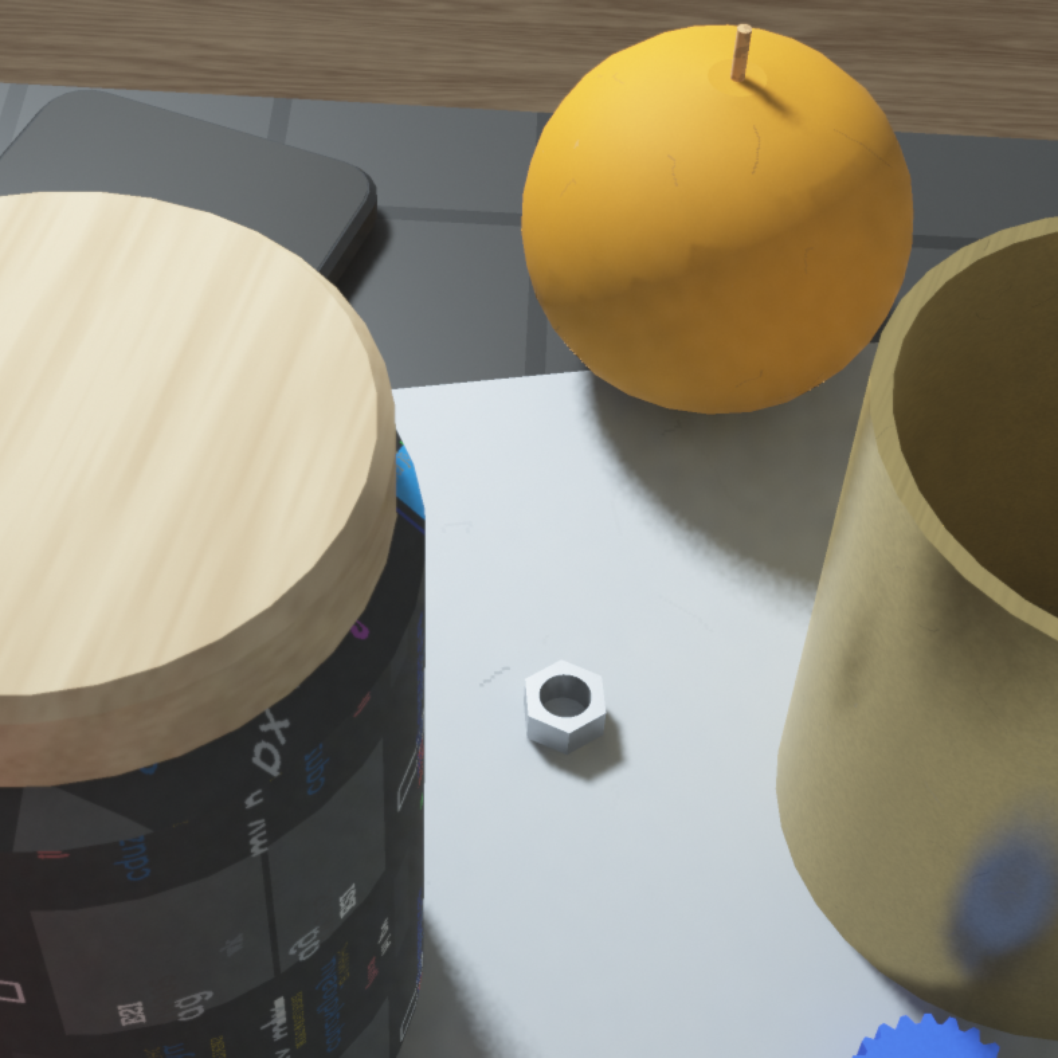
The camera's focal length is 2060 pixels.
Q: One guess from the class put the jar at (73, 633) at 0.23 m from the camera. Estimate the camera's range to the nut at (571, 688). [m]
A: The camera depth at the nut at (571, 688) is 0.347 m.
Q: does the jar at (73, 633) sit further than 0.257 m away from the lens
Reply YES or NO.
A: NO.
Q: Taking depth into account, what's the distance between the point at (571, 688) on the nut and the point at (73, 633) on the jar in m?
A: Straight-line distance, the point at (571, 688) on the nut to the point at (73, 633) on the jar: 0.156 m.
